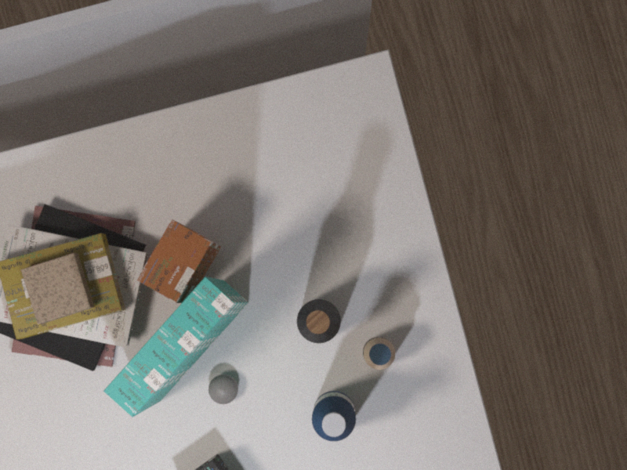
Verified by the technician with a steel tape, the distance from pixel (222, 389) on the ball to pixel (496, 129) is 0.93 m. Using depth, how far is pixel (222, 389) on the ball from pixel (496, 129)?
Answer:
0.93 m
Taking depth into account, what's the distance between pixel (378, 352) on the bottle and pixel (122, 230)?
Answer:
around 0.35 m
